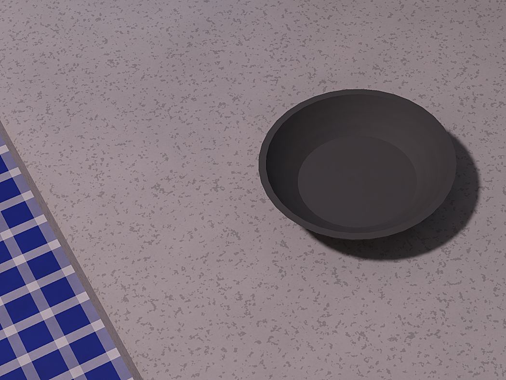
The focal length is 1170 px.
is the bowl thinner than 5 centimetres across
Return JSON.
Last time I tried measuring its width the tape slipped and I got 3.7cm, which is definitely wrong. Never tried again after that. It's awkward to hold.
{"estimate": false}
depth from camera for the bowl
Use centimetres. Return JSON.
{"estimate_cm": 48.2}
